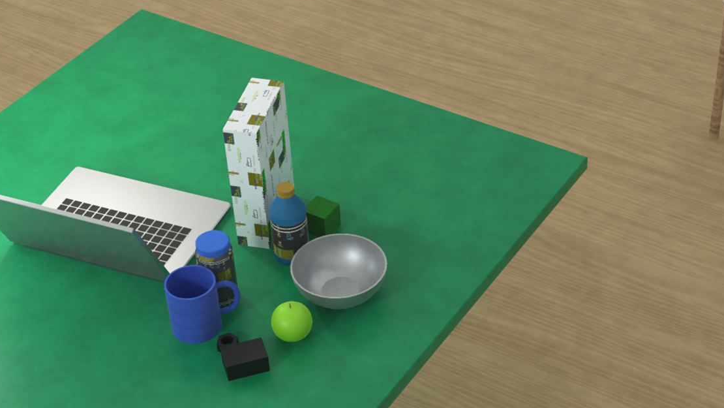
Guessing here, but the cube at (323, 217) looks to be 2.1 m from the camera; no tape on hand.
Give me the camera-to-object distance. about 2.55 m
